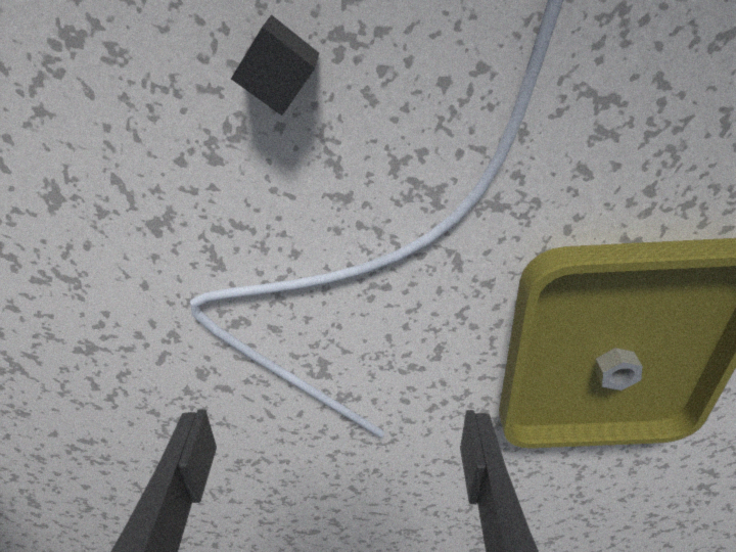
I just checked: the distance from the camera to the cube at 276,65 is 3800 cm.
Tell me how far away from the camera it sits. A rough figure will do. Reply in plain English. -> 3800 cm can't be right. It looks like about 21 cm.
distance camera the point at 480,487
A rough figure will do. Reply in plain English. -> Looks like 13 cm.
